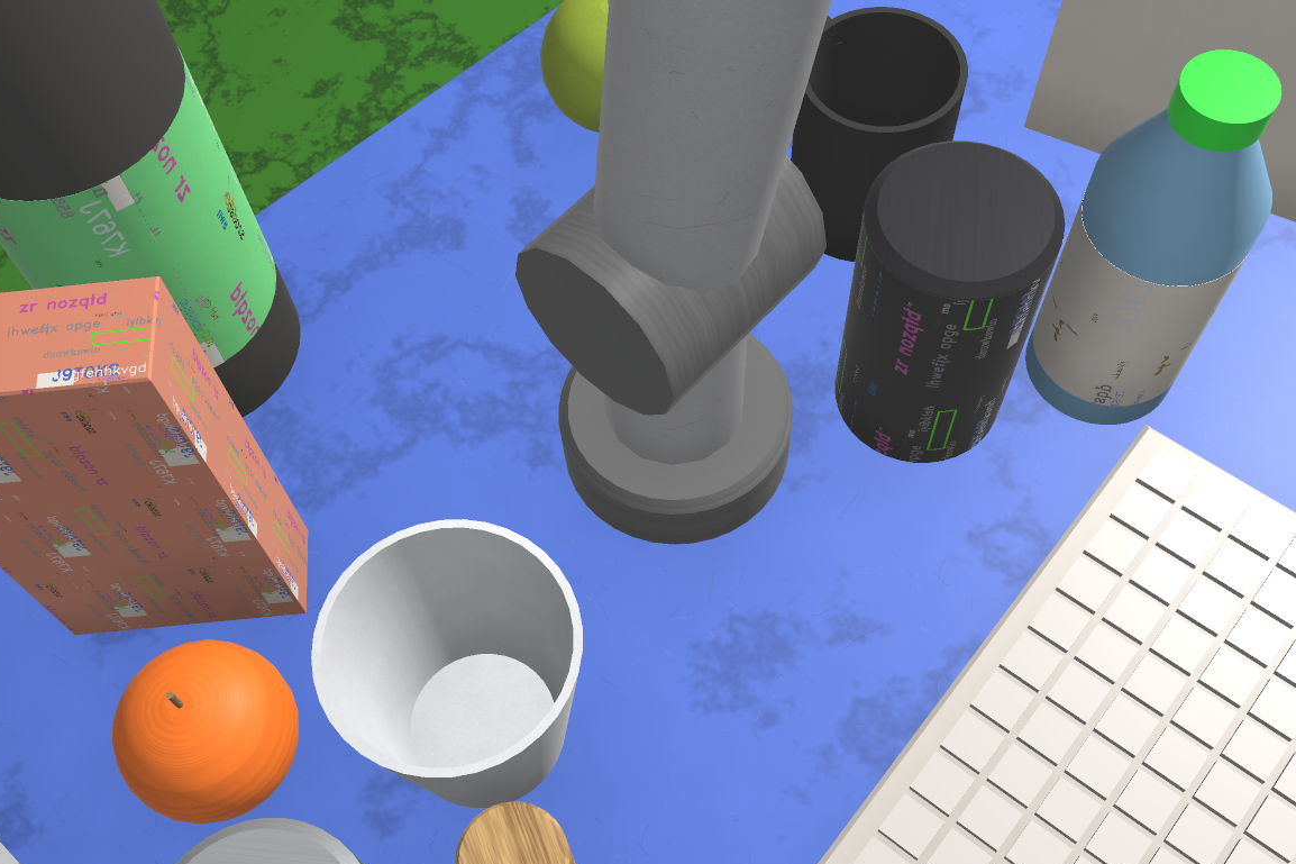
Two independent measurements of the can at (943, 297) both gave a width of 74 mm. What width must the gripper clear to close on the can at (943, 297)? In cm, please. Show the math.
Actual span = 7.4 cm (your figure)
No estimate is needed, so the answer is 7.4 cm.
